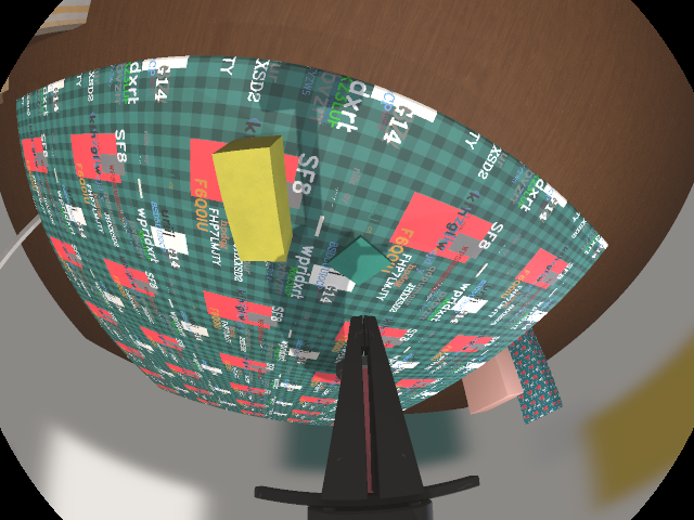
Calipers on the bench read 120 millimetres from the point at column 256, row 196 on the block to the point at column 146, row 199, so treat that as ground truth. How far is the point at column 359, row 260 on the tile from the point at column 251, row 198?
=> Straight line: 98 millimetres.
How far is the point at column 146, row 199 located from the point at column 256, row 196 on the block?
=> Straight line: 120 millimetres.
